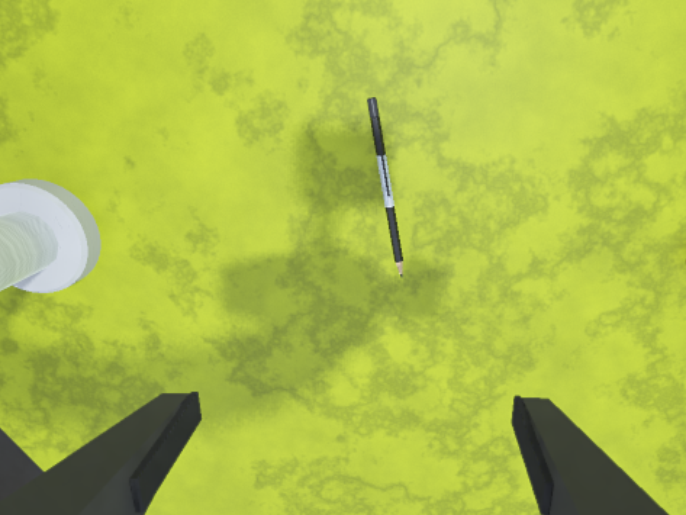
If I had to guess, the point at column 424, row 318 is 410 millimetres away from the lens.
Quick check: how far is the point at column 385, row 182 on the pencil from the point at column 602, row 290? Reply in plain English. About 206 millimetres.
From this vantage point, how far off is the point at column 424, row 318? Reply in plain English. Maybe 415 millimetres.
